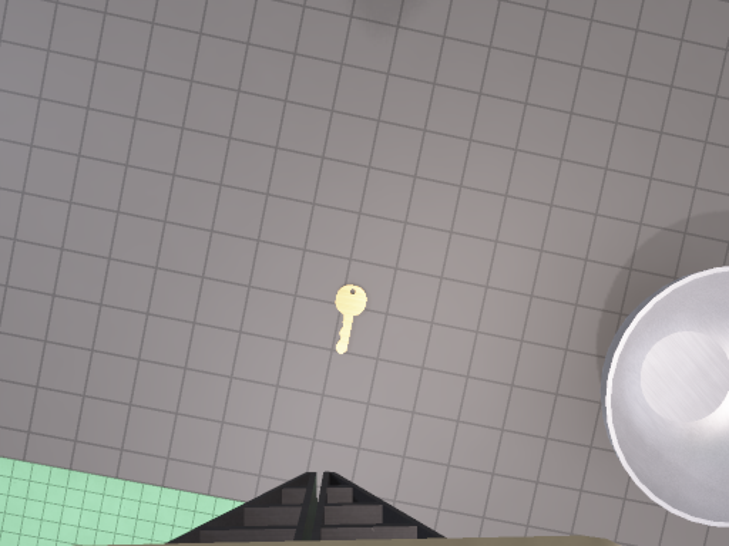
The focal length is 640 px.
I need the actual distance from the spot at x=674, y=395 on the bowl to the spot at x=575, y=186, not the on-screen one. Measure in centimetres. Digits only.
16.6
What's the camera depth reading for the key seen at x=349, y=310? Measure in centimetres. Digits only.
45.3
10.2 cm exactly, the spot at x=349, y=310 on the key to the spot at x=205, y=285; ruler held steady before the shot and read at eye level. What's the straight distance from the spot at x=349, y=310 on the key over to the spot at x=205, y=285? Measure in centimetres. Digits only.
10.2
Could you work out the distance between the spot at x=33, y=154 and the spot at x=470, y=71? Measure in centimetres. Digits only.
30.6
